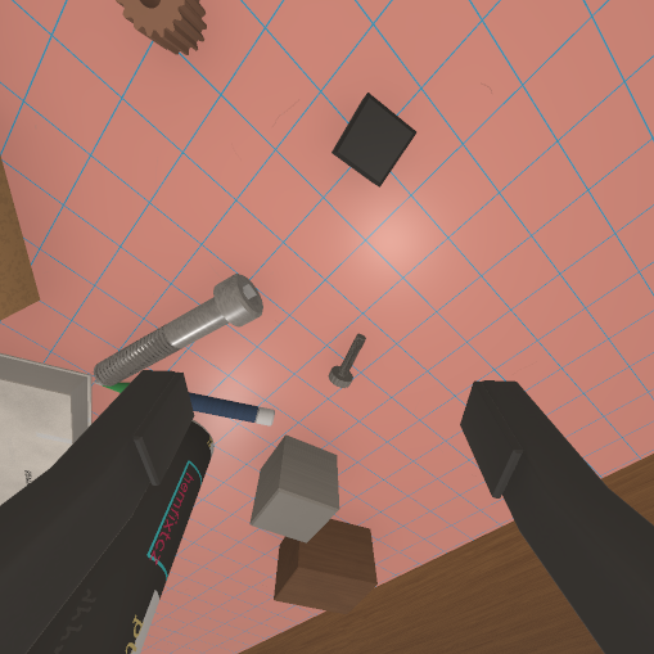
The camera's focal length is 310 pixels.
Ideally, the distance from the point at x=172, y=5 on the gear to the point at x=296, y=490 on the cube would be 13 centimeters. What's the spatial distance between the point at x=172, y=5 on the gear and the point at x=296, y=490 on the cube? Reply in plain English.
Close to 22.7 centimeters.
